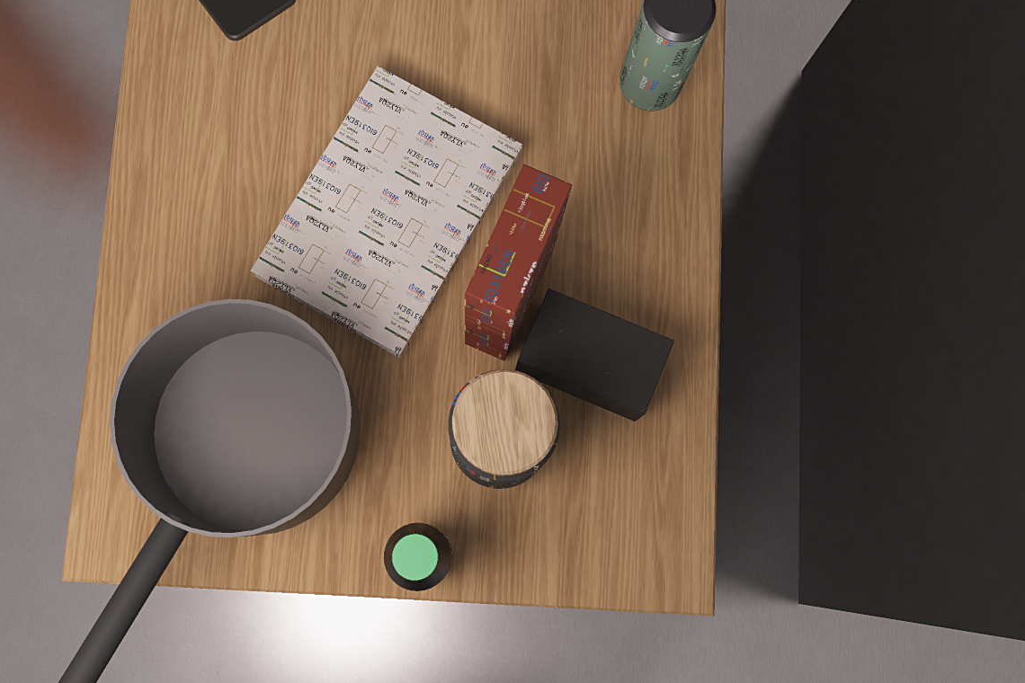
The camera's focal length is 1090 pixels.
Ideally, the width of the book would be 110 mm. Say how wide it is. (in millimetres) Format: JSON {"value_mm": 139}
